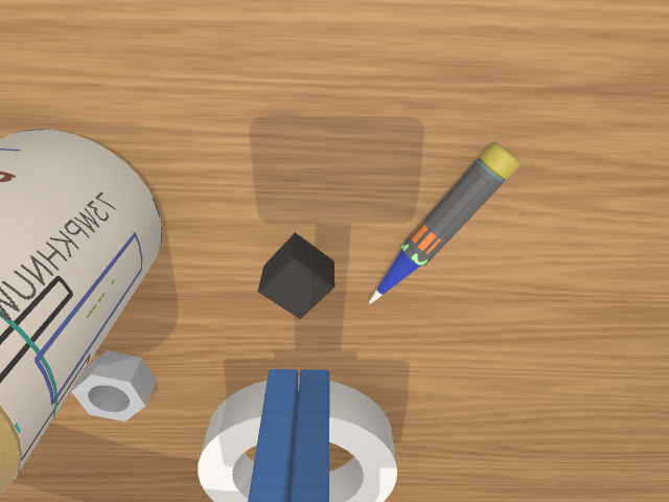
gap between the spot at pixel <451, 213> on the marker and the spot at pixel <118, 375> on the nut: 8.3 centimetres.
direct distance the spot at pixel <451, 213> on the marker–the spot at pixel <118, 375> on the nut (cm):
8.3
